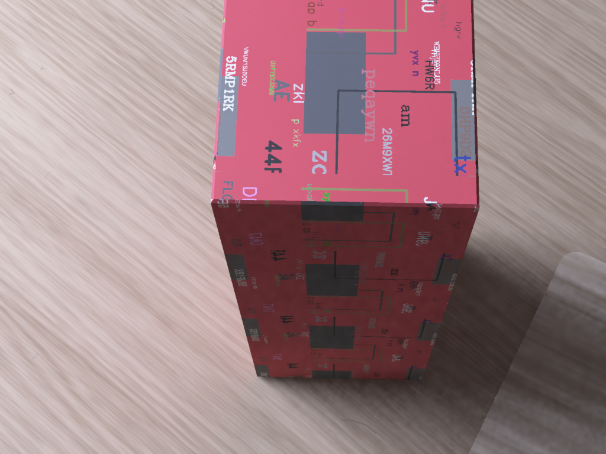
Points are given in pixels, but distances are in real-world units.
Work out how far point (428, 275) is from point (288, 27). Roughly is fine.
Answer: 9 cm
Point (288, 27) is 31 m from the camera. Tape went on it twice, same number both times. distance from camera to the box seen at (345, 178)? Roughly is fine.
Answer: 29 cm
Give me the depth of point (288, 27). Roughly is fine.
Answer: I think there's been a mix-up: it looks like 31 cm, not 31 m.
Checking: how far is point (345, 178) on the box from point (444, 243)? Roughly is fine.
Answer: 4 cm
